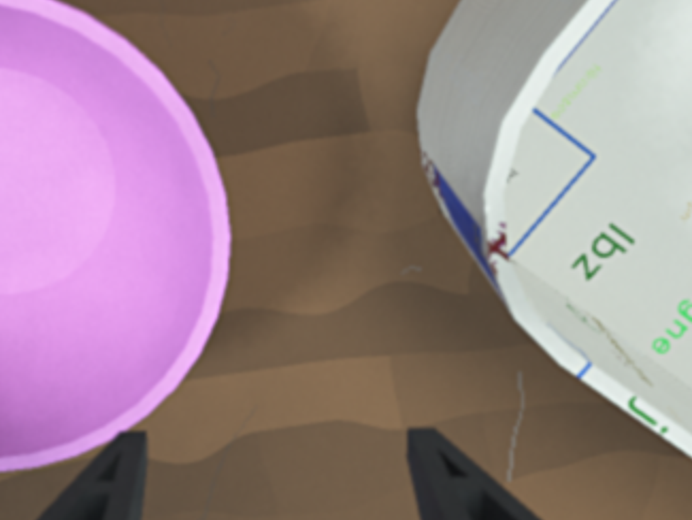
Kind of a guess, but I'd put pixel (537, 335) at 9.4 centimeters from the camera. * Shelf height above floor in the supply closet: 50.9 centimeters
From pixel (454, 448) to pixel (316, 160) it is 10.1 centimeters.
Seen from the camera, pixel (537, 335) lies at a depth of 20.9 centimeters.
